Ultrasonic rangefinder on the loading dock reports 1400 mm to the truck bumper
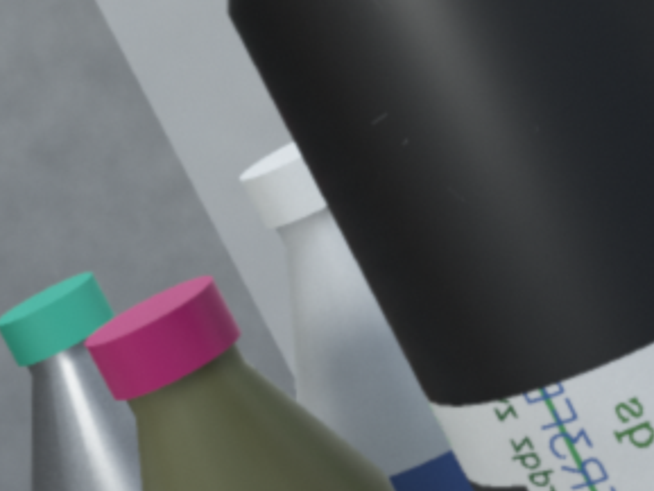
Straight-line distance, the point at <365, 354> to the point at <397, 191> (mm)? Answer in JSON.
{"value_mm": 182}
